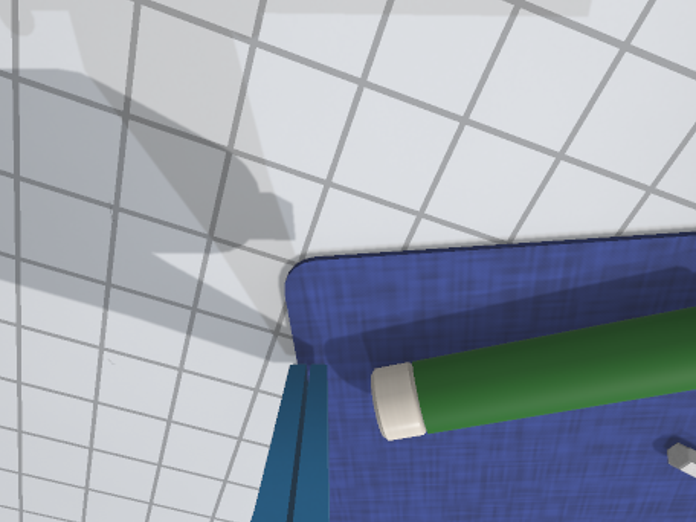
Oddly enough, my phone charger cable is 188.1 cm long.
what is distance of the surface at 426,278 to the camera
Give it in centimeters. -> 10.6 cm, roughly.
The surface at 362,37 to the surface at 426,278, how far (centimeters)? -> ~5.1 cm
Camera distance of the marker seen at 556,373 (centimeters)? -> Looks like 10 cm.
